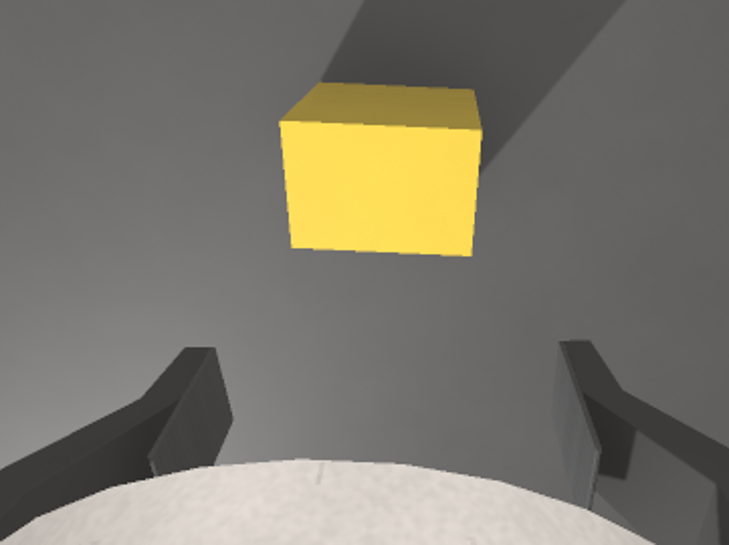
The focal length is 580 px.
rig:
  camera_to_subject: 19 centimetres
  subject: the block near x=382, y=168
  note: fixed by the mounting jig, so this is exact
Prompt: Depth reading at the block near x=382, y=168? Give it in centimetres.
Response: 19

